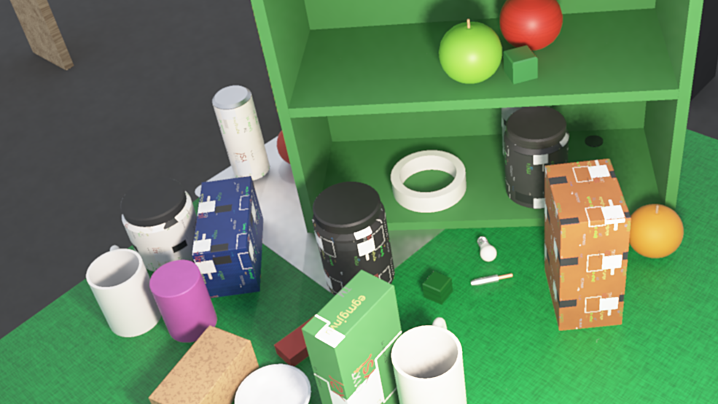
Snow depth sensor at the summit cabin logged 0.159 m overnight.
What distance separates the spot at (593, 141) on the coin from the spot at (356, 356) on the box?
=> 0.539 m
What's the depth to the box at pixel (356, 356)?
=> 0.833 m
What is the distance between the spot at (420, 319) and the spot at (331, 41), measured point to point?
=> 0.375 m
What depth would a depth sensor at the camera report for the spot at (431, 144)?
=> 1.242 m
